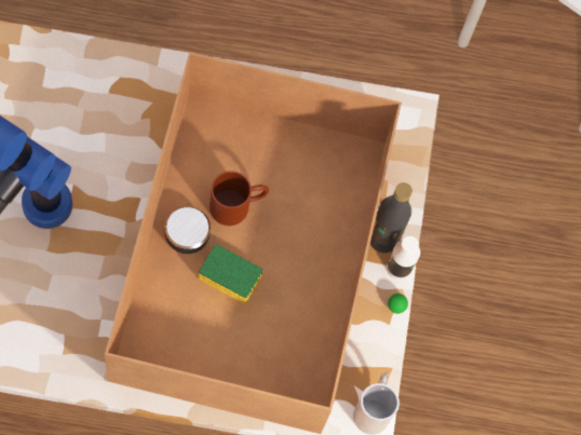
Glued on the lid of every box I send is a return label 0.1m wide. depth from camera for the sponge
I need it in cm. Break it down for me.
True size ≈ 7.3 cm
Opposite edges: (220, 291), (239, 257)
Apparent size = √((239 - 220)² + (291 - 257)²) = 39 px
Focal length ≈ 1510 px
Distance = focal length · true size / apparent size = 1510 · 7.3 / 39 = 282.6 cm
